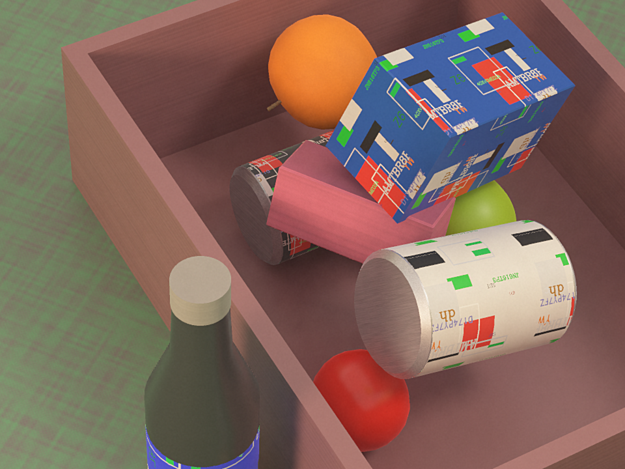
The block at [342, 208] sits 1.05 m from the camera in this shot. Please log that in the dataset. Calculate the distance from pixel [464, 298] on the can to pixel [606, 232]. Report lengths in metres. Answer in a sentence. In the real scene, pixel [464, 298] on the can and pixel [606, 232] are separated by 0.2 m, point to point.
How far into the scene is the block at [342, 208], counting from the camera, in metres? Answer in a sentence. The camera depth at the block at [342, 208] is 1.05 m.
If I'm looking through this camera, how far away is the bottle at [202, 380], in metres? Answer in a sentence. The camera is separated from the bottle at [202, 380] by 0.9 m.
